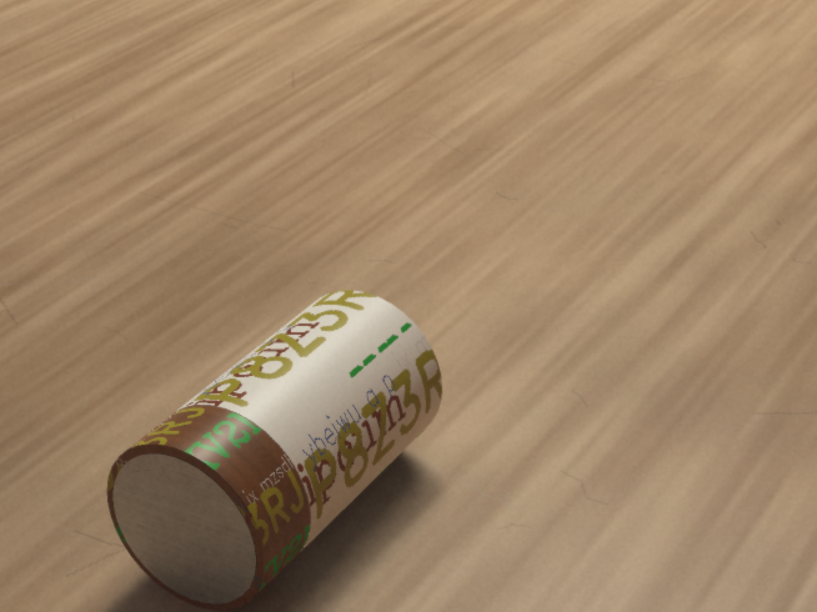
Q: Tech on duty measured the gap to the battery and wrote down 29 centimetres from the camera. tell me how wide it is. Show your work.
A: Distance ~ 29.0 cm (given)
Endpoints: (216, 380), (339, 511)
Span in the image = sqrt((339 - 216)**2 + (511 - 380)**2) = 180 px
Focal length ~ 1640 px
Actual span = distance * span in the image / focal length = 29.0 * 180 / 1640 = 3.2 cm
